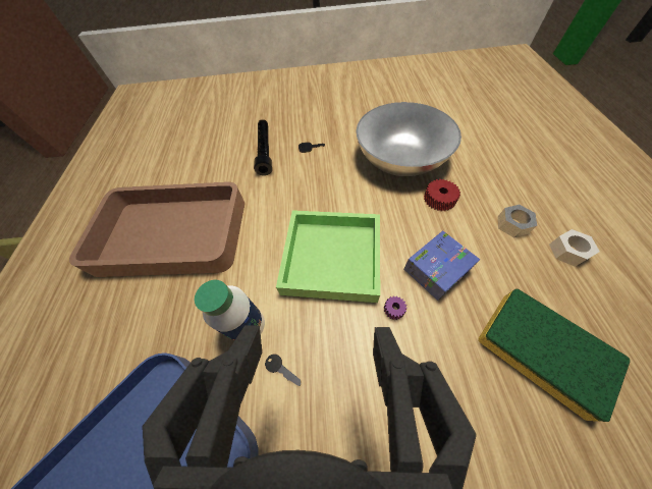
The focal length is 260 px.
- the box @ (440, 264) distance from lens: 31.6 cm
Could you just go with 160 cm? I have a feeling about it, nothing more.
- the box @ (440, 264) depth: 31.6 cm
